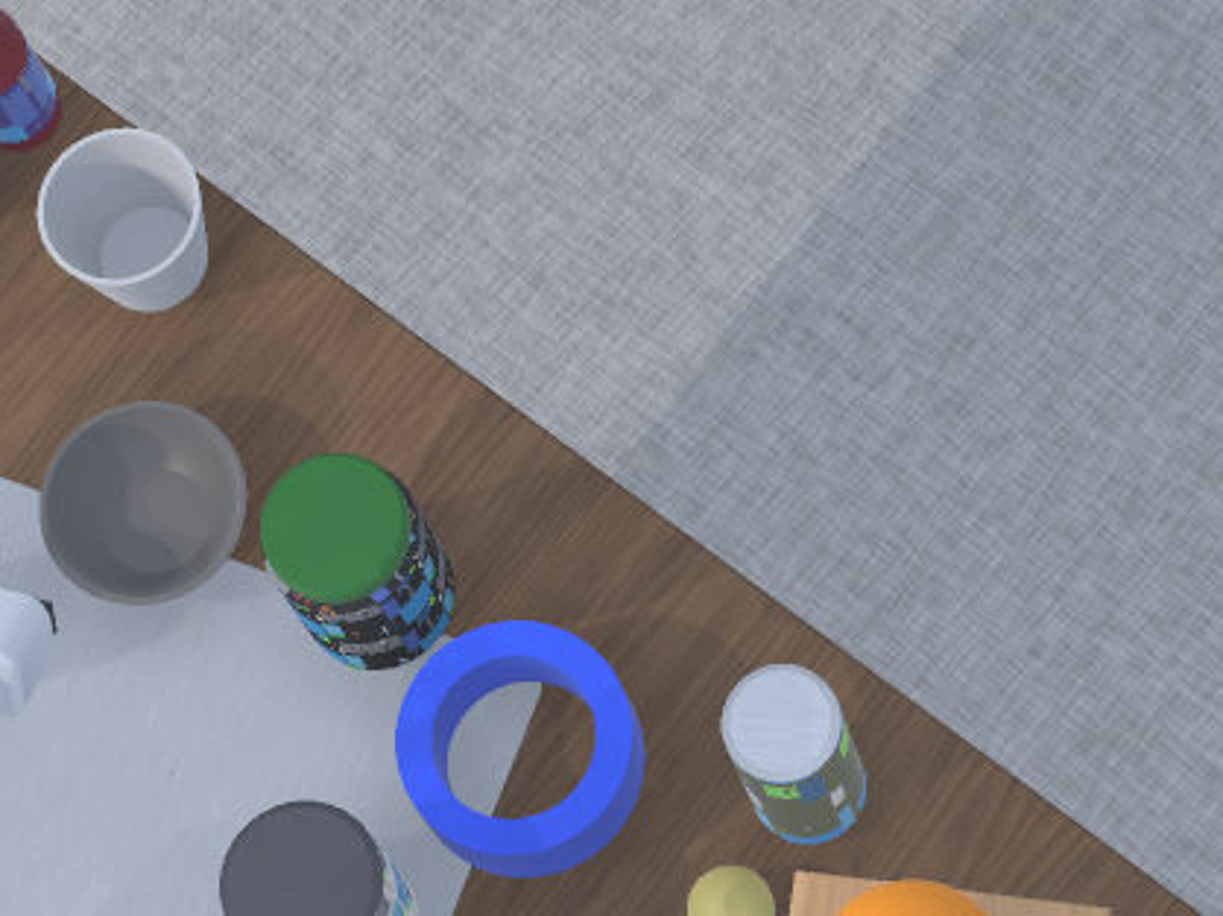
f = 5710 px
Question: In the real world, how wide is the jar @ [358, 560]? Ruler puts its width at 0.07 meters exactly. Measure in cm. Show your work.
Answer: True span = 7.0 cm (from the question)
Answer: 7.0 cm
